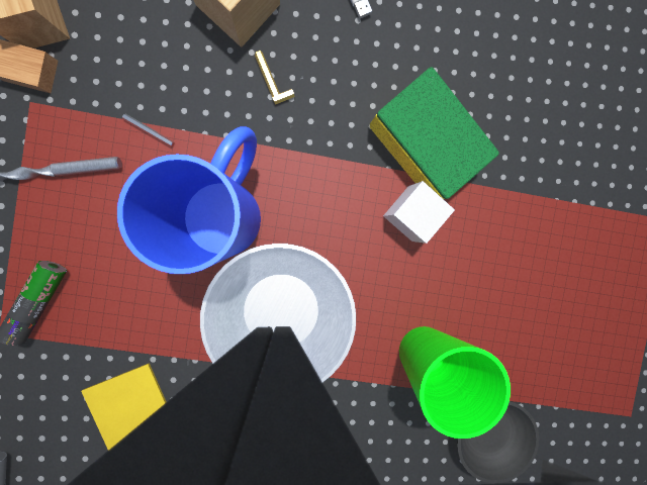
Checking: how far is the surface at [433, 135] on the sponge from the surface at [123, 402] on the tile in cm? 35.5
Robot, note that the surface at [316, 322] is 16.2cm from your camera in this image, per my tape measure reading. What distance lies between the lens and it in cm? 16.2
